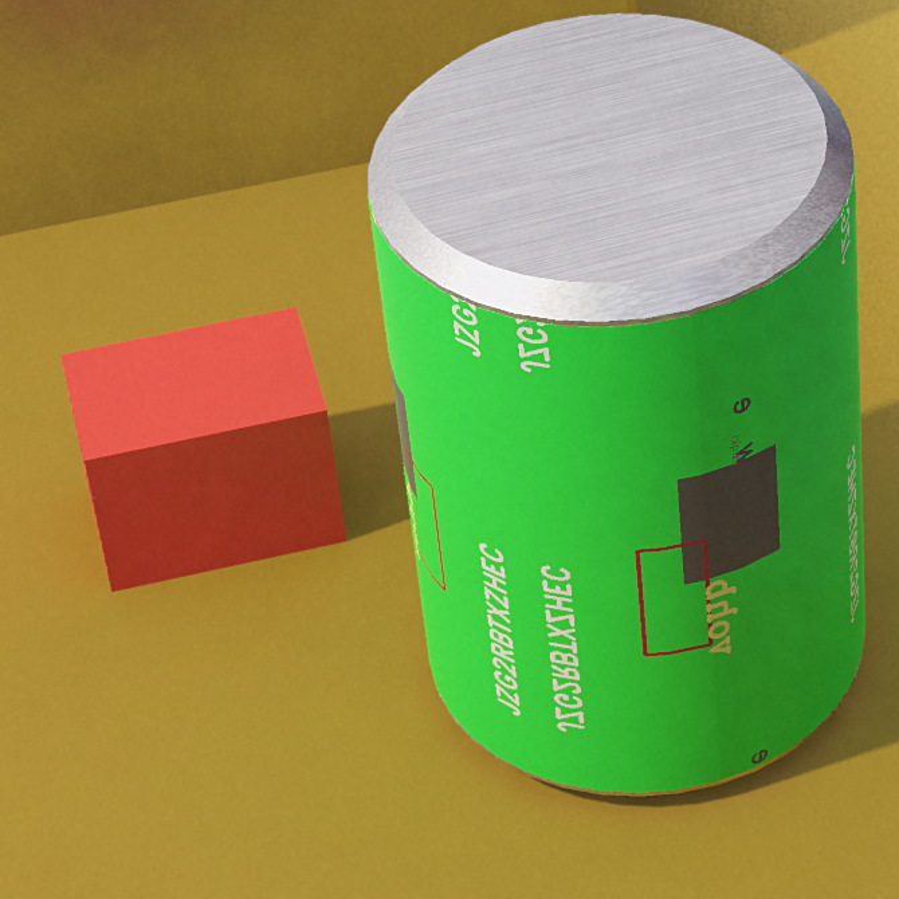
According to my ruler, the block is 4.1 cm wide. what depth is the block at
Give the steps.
Actual size ≈ 4.1 cm, as given
Opposite edges: (86, 473), (328, 422)
Apparent size = √((328 - 86)² + (473 - 422)²) = 247 px
Focal length ≈ 3820 px
Distance from the camera = focal length · actual size / apparent size = 3820 · 4.1 / 247 = 63.4 cm
